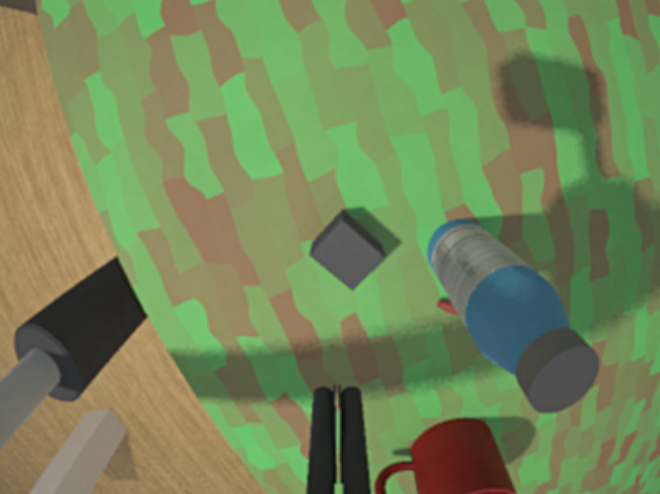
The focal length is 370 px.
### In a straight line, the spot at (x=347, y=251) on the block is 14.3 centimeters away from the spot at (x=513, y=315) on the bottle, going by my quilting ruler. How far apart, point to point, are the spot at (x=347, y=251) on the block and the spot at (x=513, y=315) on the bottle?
14.3 centimeters, as you mentioned.

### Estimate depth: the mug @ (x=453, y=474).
31.5 centimeters.

